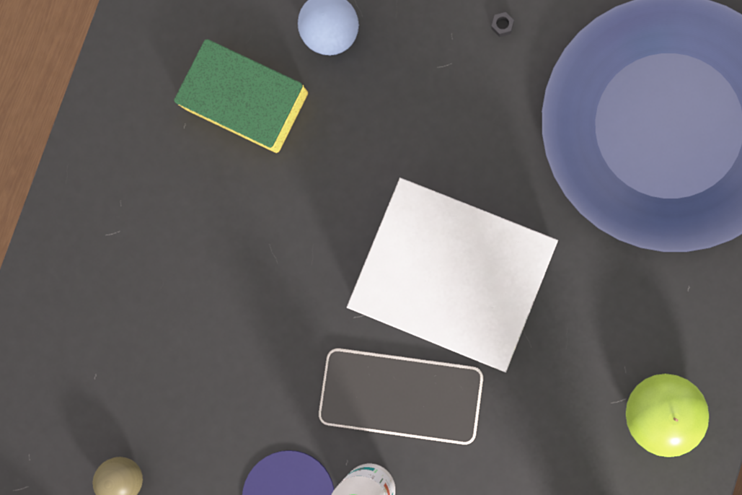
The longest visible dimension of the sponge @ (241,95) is 4.3 in.
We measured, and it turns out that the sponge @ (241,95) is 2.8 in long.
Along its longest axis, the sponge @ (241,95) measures 2.8 in.
